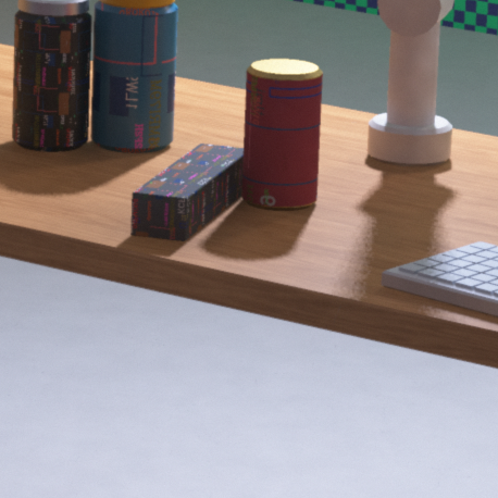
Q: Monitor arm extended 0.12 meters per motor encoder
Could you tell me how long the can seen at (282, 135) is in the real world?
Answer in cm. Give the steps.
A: Depth ≈ 282.4 cm
Edge pixels: (279, 210), (285, 60)
Size in pixels = sqrt((285 - 279)^2 + (210 - 60)^2) = 150 px
Focal length ≈ 3260 px
Actual size = depth * size in pixels / focal length = 282.4 * 150 / 3260 = 13.0 cm
